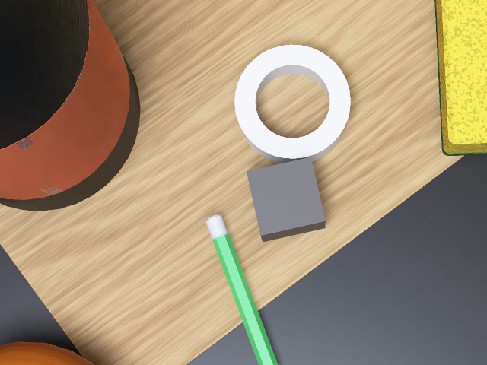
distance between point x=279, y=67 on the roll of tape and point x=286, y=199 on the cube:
2.3 inches
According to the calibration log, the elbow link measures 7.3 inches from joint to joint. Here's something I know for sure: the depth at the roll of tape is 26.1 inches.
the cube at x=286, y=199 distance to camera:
25.4 inches
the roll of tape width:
1.9 inches
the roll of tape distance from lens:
26.1 inches
